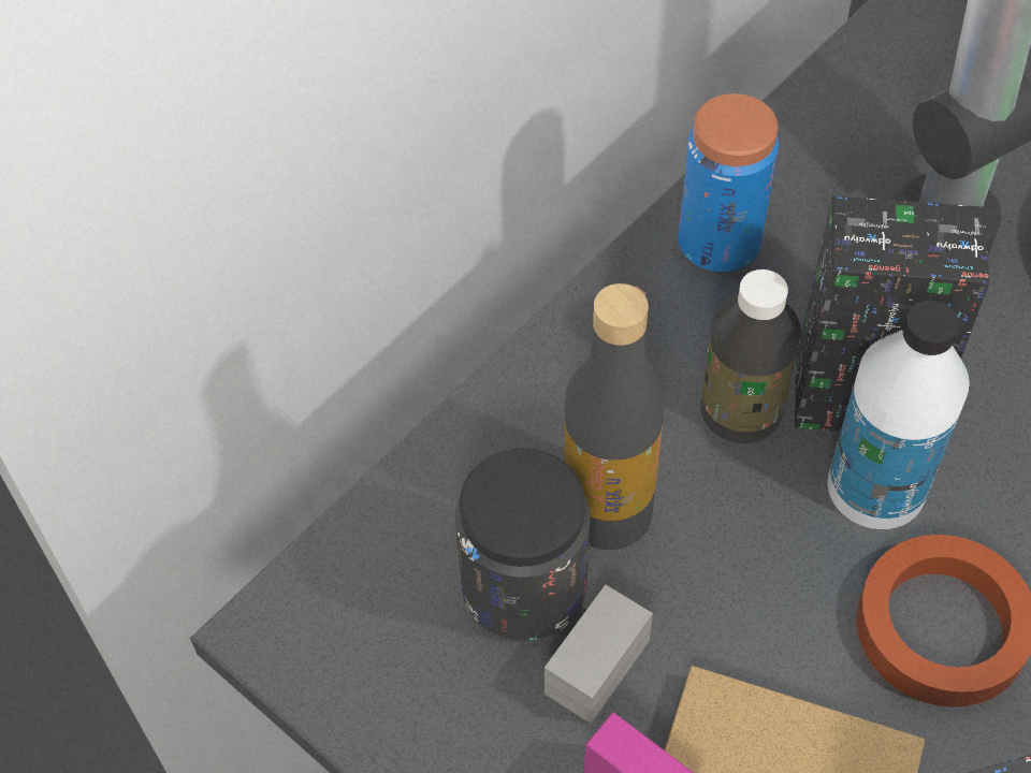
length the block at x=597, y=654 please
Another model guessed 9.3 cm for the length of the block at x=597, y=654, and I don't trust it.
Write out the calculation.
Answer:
Distance from the camera ≈ 99.0 cm
Edge pixels: (562, 703), (633, 602)
Size in pixels = √((633 − 562)² + (703 − 602)²) = 123 px
Focal length ≈ 1600 px
Physical size = distance from the camera × size in pixels / focal length = 99.0 × 123 / 1600 = 7.6 cm
